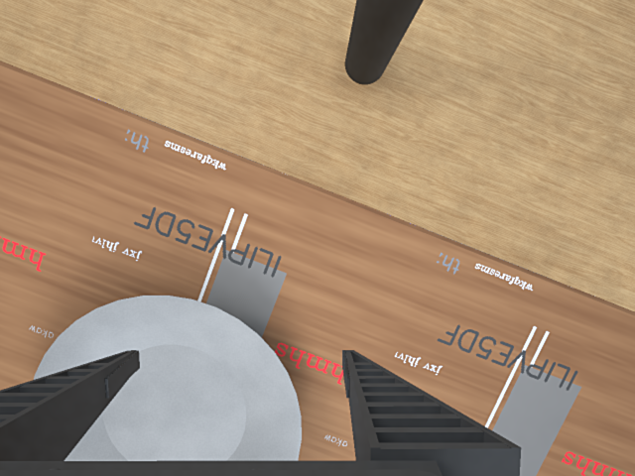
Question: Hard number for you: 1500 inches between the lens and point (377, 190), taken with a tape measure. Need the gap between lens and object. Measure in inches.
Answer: Roughly 36 inches. The 1500 inches figure must have the wrong number or unit.

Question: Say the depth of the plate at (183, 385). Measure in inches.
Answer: 9.1 inches.

